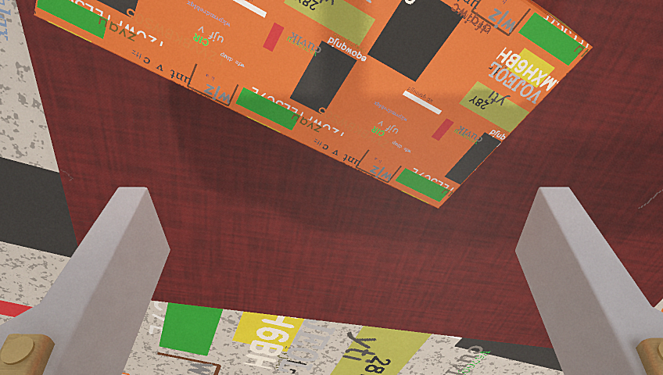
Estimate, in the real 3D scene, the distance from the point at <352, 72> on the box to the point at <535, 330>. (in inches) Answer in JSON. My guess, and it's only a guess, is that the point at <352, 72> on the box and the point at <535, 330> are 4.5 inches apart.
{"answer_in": 9.1}
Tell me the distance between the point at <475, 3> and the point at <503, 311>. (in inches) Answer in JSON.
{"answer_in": 8.1}
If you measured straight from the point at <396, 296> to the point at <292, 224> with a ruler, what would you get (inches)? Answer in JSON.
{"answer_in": 3.3}
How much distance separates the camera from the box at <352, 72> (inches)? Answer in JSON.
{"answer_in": 6.2}
